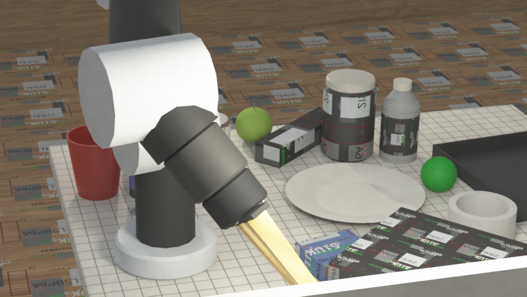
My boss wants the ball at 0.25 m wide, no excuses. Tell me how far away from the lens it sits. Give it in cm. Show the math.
Physical span ≈ 5.5 cm
Opposite edges: (420, 174), (456, 174)
Span in the image = 456 - 420 = 36 px
Focal length ≈ 1150 px
Distance from the camera = focal length * physical span / span in the image = 1150 * 5.5 / 36 = 175.7 cm
